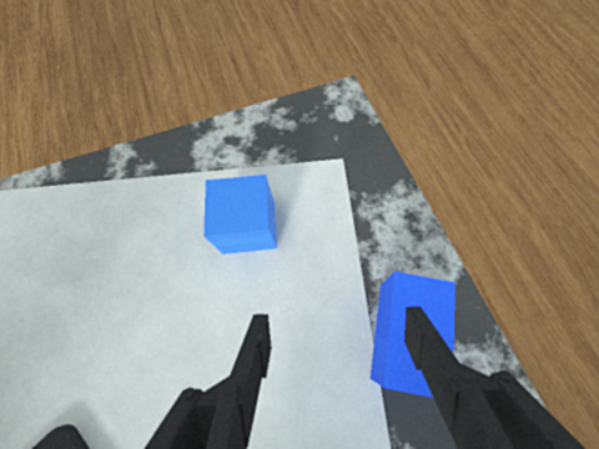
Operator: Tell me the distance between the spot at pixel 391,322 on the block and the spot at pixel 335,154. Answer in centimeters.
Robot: 18.4 centimetres
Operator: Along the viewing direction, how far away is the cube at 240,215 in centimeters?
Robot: 24.3 centimetres
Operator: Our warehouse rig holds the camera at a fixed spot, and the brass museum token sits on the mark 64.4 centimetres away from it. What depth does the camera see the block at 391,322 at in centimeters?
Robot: 19.9 centimetres
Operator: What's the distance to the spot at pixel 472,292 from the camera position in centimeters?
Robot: 25.6 centimetres
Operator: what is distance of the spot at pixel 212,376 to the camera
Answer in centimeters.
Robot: 24.7 centimetres
